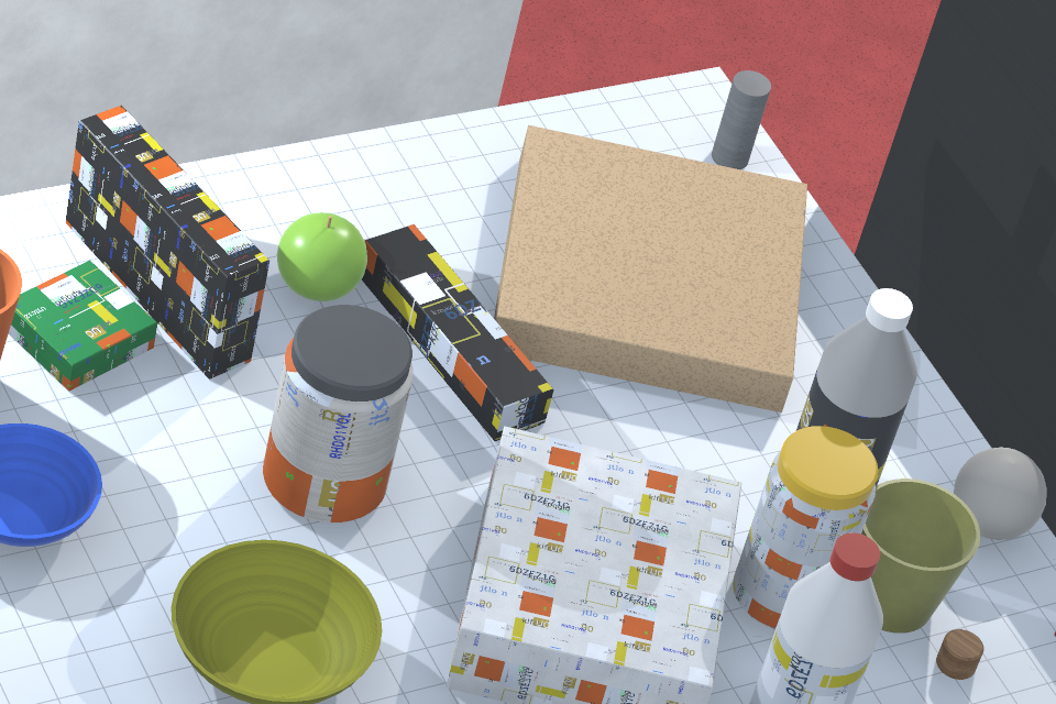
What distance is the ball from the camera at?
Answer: Roughly 2.62 meters.
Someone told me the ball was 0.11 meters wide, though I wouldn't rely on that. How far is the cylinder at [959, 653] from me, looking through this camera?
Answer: The camera is 2.55 meters from the cylinder at [959, 653].
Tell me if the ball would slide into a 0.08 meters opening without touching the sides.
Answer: Yep.
